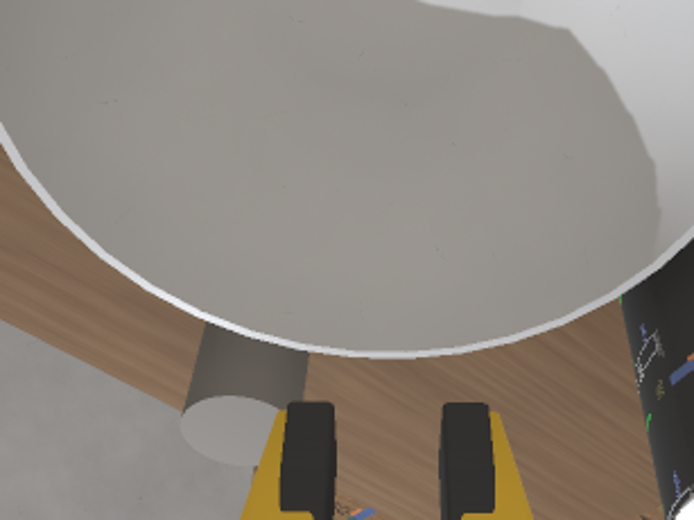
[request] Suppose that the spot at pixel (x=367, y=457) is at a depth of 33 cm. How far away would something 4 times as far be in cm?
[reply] 132 cm
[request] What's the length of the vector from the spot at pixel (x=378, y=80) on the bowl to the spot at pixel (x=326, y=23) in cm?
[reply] approximately 1.9 cm
